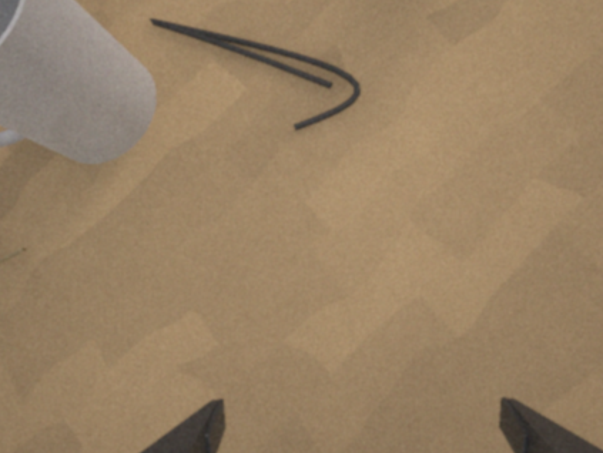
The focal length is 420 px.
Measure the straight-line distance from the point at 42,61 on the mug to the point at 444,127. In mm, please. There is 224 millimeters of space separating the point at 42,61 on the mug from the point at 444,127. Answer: 224 millimeters.
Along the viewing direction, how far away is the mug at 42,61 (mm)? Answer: 220 millimeters.
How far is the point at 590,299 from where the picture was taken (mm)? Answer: 216 millimeters.
